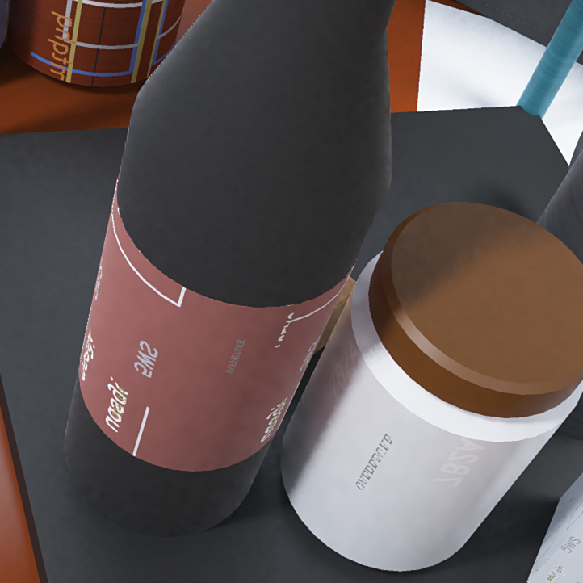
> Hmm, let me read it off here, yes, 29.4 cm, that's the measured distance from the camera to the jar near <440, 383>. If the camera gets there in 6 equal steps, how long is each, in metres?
0.049
